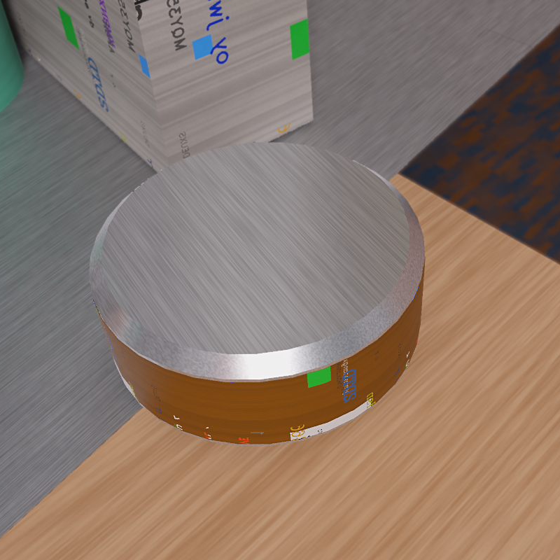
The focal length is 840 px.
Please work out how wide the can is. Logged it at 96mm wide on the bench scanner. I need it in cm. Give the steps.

Real size ≈ 9.6 cm (given)
There's nothing to calculate: the width is 9.6 cm.
